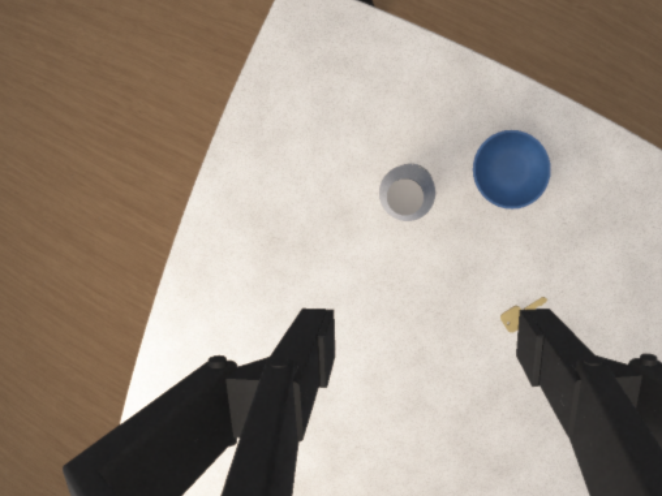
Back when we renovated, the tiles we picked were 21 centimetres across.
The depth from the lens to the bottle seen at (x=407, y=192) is 43 centimetres.
